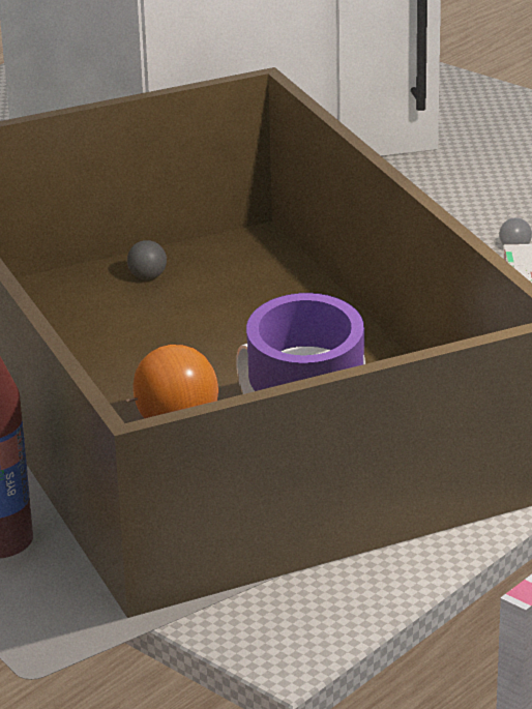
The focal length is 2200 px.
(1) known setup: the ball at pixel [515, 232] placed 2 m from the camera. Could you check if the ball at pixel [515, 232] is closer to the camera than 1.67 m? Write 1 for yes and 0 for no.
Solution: 0
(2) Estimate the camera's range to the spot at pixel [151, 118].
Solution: 1.98 m.
